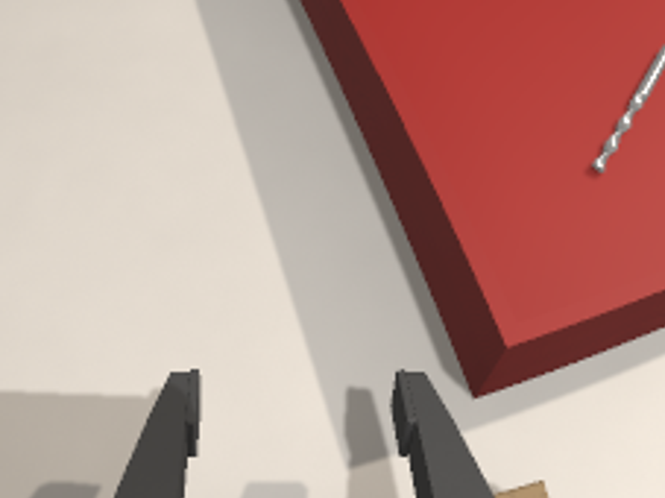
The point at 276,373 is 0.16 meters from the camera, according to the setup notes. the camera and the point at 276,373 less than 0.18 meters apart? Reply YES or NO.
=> YES
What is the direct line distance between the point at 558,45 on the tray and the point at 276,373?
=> 0.13 meters
